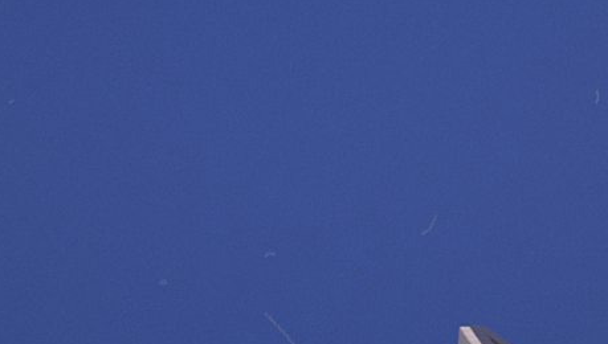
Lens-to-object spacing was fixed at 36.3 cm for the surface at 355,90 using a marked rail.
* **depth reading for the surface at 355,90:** 36.3 cm
